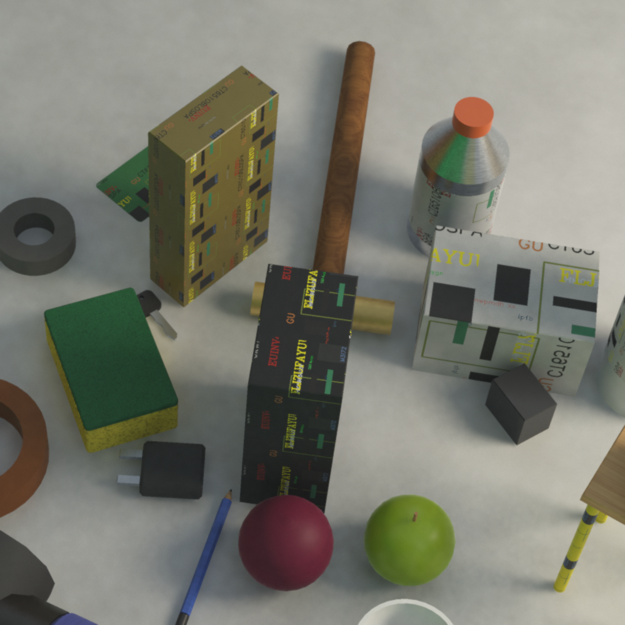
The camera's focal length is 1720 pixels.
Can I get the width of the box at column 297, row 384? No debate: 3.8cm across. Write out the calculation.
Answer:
True size = 3.8 cm (from the question)
So the width is 3.8 cm.
